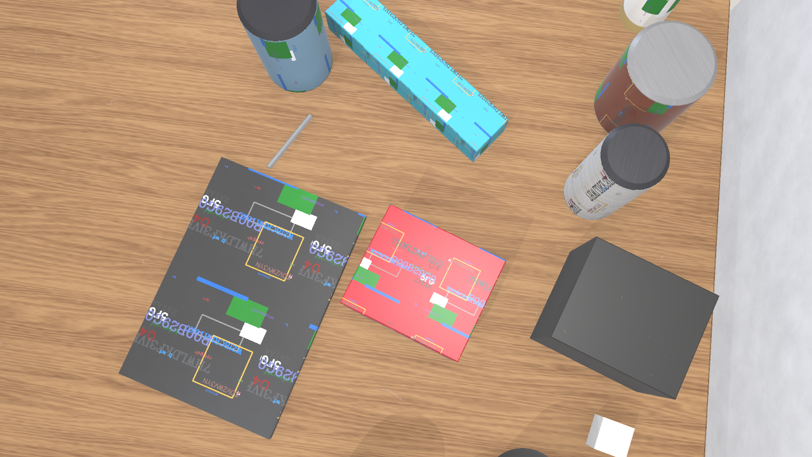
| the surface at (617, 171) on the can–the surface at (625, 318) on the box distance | 11.7 centimeters. |
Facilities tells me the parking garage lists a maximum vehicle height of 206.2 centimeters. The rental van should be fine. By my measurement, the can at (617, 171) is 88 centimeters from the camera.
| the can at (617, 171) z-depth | 88 centimeters. |
